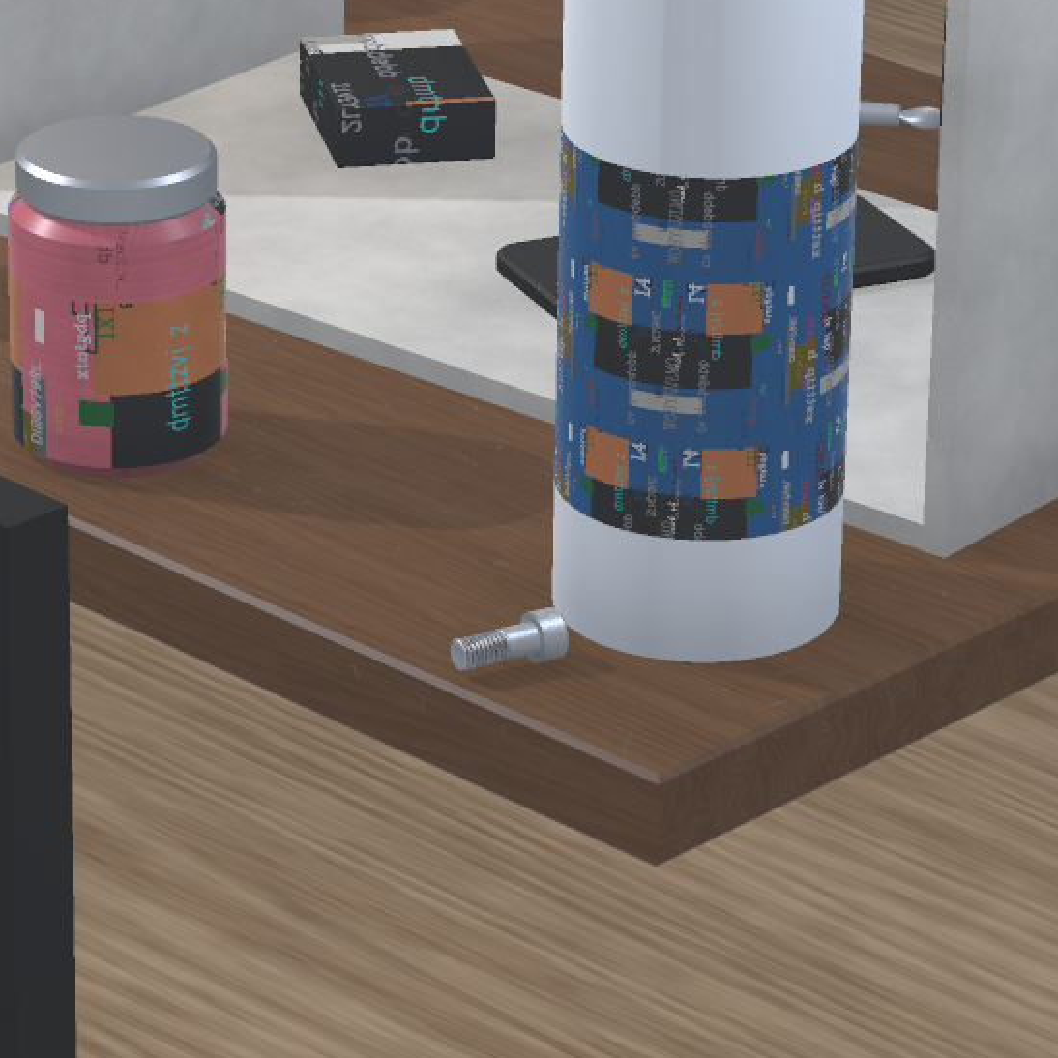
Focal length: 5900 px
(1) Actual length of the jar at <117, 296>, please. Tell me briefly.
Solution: The longest visible dimension of the jar at <117, 296> is 0.12 meters.
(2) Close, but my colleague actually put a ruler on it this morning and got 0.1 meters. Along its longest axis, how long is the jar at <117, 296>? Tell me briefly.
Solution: The true length of the jar at <117, 296>, not its pixel size, is 0.1 meters.
